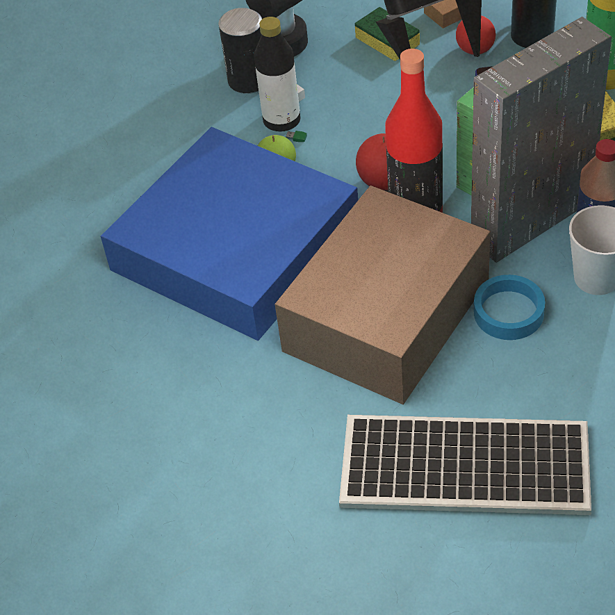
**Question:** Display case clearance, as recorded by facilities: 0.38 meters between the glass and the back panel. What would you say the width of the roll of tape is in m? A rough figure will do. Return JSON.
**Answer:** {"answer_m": 0.1}

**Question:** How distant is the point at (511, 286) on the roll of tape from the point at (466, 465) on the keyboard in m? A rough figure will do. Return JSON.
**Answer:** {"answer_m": 0.3}

